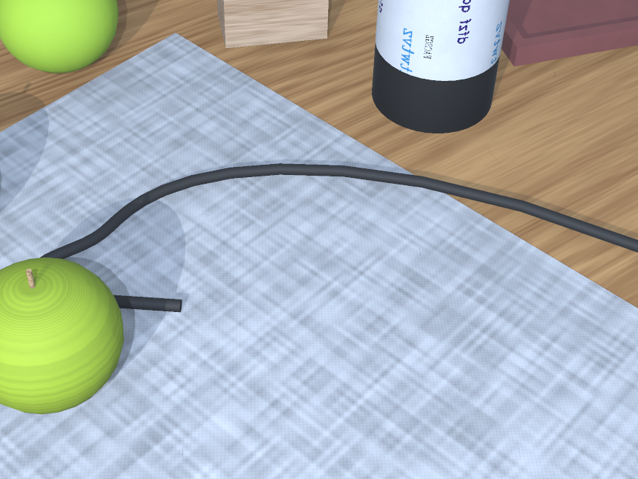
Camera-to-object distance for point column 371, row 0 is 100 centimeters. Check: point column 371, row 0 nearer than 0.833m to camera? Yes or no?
No.
